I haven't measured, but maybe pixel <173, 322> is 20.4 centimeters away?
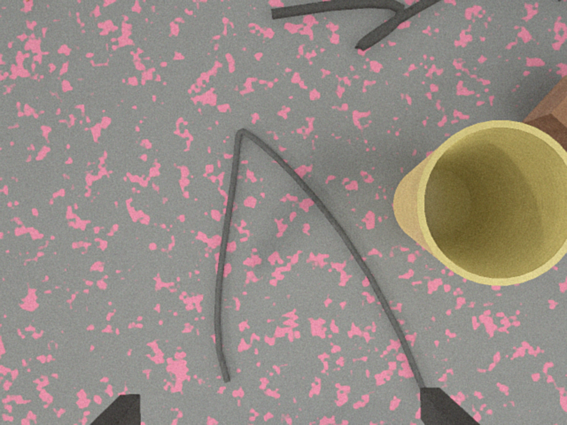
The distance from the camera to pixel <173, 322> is 24.8 centimeters.
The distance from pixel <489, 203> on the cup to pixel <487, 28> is 11 centimeters.
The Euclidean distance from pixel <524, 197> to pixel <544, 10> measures 13.2 centimeters.
